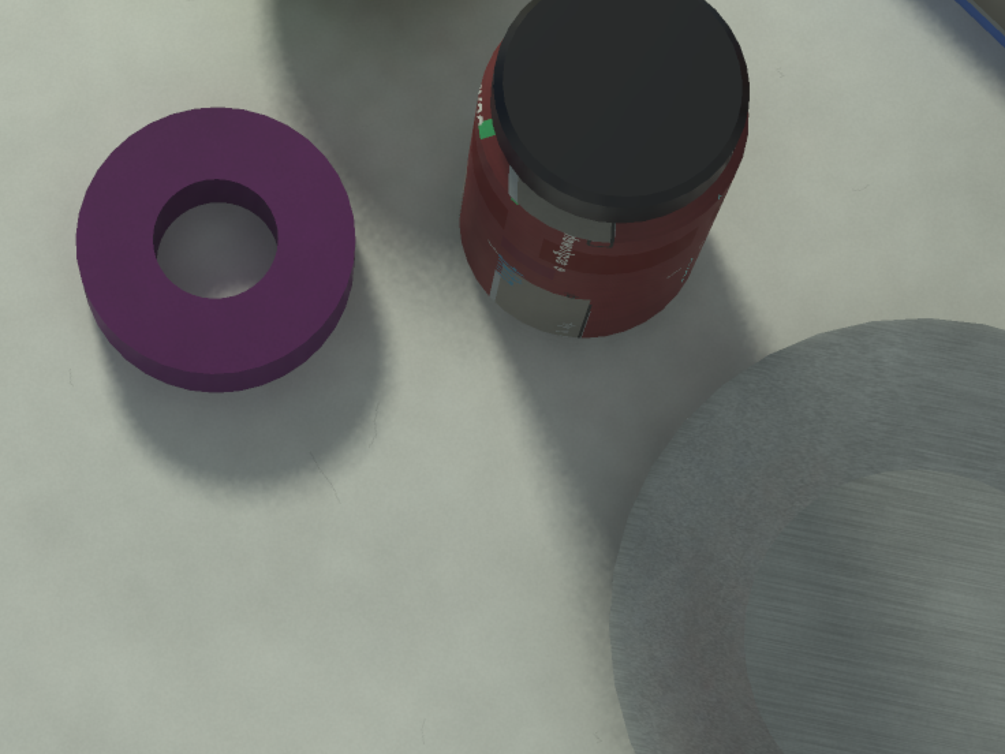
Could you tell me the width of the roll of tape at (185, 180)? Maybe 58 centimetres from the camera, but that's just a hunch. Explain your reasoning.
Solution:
Distance ~ 69.2 cm
Edges: (82, 283), (352, 215)
Apparent span = sqrt((352 - 82)**2 + (283 - 215)**2) = 278 px
Focal length ~ 2720 px
True span = distance * apparent span / focal length = 69.2 * 278 / 2720 = 7.1 cm
